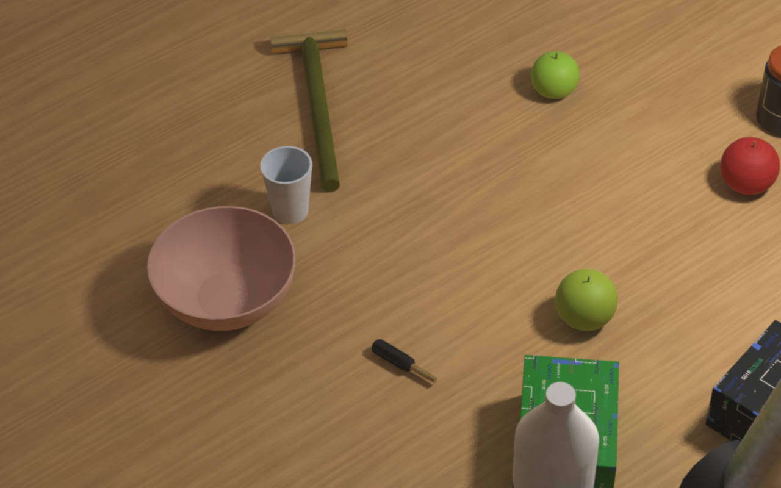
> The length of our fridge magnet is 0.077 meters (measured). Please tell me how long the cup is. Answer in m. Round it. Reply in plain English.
Around 0.1 meters long.
